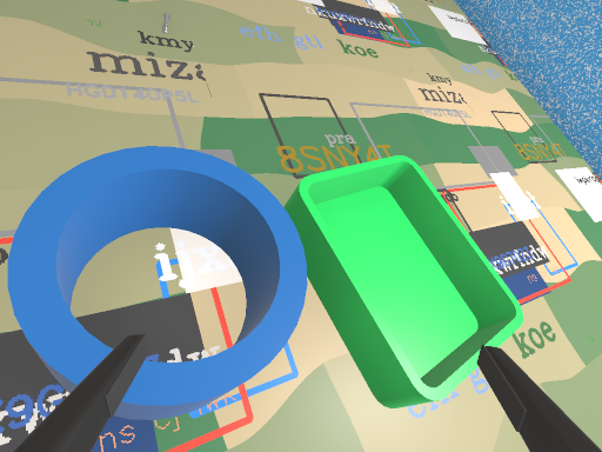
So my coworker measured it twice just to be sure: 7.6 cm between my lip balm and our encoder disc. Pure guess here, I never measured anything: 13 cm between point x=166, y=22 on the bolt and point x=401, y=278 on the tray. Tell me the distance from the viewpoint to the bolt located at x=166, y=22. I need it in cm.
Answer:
26.2 cm
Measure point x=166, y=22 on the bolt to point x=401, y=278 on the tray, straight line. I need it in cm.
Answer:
24.5 cm
